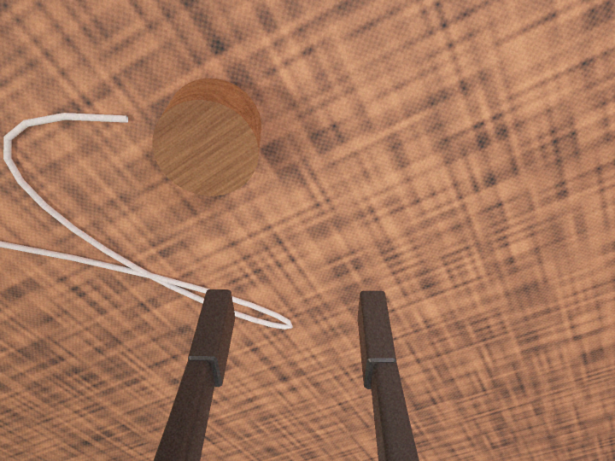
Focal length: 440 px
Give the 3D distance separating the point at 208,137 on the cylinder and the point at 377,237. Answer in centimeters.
roughly 11 cm
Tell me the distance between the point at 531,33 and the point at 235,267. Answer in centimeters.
roughly 18.2 cm
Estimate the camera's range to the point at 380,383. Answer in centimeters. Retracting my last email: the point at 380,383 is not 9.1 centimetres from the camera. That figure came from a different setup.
roughly 8.3 cm
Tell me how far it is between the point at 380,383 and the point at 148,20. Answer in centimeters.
roughly 16.3 cm
